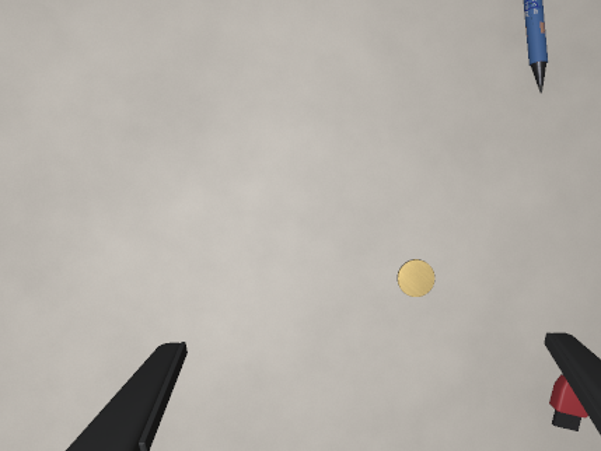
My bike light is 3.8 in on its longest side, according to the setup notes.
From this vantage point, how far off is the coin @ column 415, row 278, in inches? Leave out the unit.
9.6
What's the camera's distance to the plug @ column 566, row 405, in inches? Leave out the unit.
9.3
